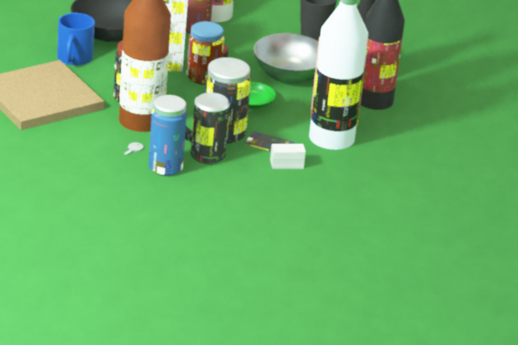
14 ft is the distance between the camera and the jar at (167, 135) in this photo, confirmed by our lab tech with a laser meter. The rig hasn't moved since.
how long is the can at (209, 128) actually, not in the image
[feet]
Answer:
About 0.5 ft
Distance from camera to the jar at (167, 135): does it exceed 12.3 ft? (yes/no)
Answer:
Yes
